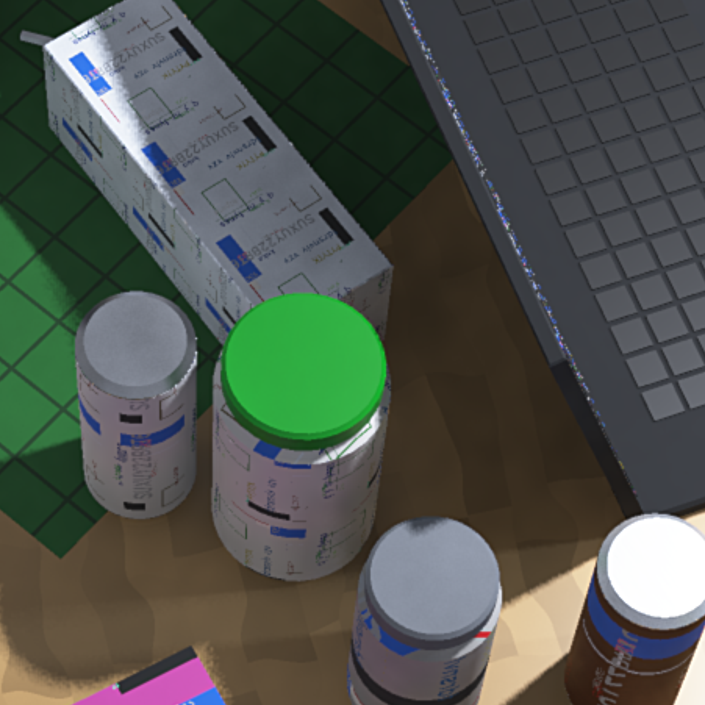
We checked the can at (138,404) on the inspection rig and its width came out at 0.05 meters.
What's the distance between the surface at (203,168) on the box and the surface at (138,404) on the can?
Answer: About 0.16 meters.
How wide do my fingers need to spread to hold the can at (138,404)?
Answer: 0.05 meters.
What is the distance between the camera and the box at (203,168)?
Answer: About 1.36 meters.
